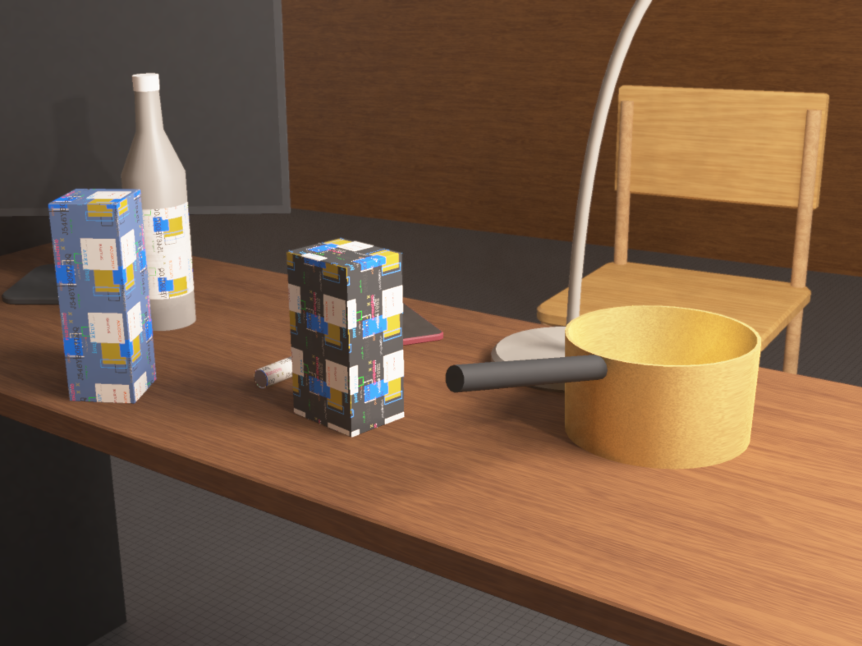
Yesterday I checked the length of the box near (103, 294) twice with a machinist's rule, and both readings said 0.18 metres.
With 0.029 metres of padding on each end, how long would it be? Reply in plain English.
That would be 0.238 metres.
